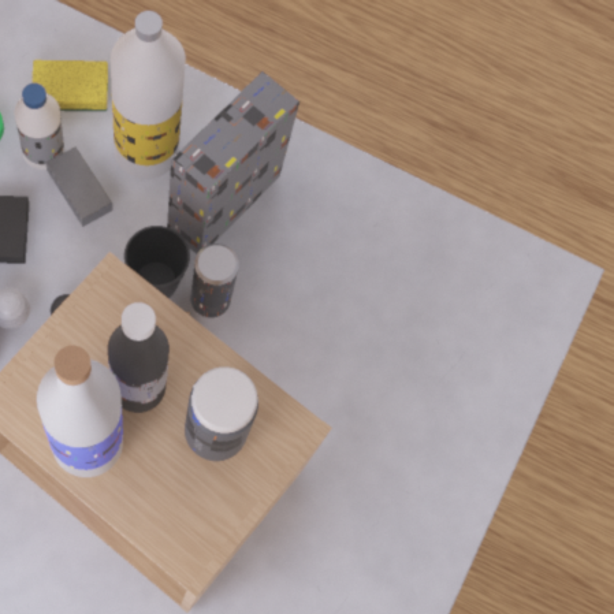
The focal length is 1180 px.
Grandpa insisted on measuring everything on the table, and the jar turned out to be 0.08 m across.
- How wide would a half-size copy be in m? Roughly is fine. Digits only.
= 0.04
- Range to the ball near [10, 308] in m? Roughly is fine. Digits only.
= 1.85
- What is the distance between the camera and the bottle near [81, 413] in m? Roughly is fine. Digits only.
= 1.29
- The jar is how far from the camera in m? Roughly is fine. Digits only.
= 1.4
